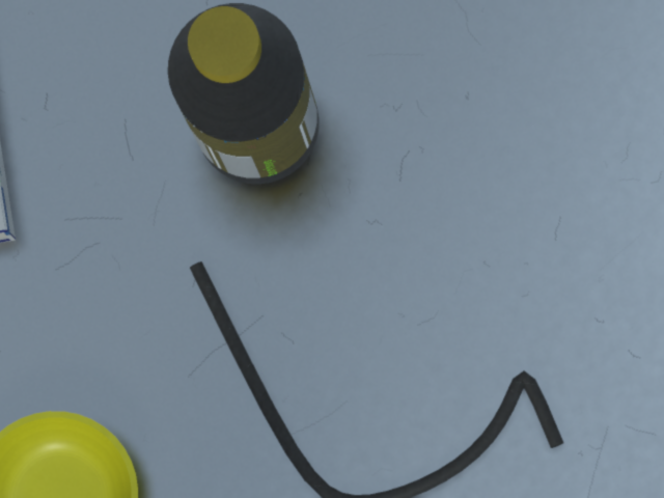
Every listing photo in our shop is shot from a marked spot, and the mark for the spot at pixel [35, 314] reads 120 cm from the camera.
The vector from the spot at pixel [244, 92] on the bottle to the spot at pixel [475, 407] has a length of 18 cm.
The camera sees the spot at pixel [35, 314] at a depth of 120 cm.
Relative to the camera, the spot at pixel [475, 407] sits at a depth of 118 cm.
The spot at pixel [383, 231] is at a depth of 120 cm.
